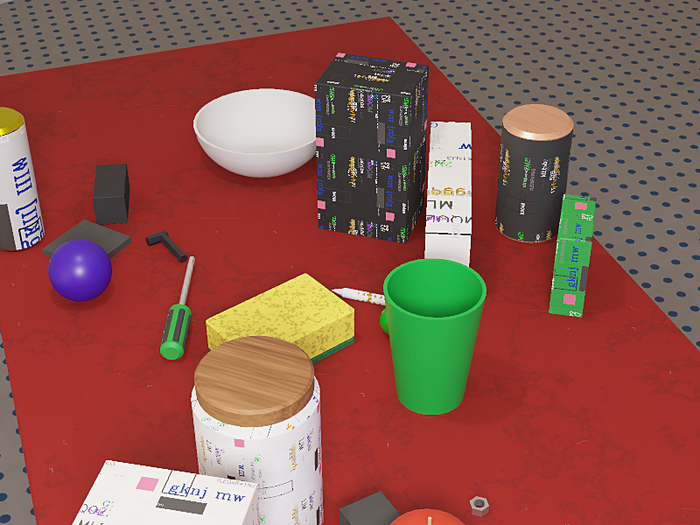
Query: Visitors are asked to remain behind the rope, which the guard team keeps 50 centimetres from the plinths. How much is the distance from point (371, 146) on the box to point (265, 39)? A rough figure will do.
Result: 48 centimetres
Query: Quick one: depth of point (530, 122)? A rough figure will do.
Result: 112 centimetres
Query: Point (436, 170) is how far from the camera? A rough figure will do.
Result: 112 centimetres
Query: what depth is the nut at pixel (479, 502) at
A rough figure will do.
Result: 89 centimetres
